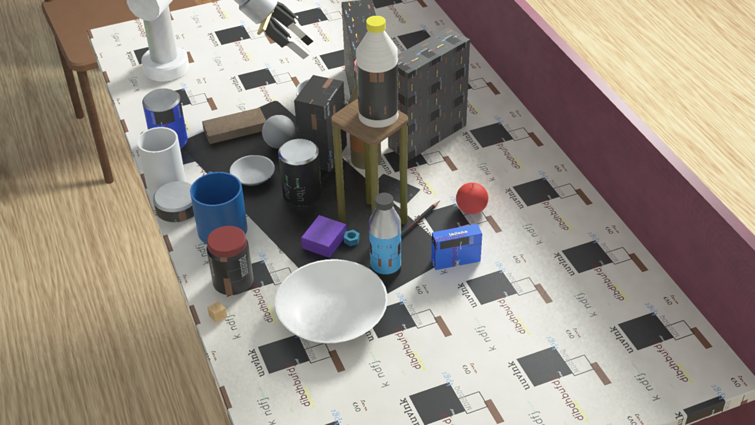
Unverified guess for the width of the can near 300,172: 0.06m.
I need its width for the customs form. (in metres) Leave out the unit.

0.07

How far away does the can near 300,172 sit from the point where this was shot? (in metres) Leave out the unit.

1.93

